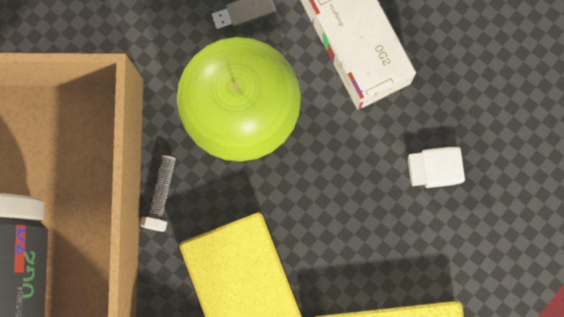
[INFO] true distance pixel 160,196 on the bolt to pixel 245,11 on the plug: 14.7 cm
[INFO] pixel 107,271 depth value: 71.4 cm
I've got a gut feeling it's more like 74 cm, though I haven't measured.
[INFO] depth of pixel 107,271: 71.4 cm
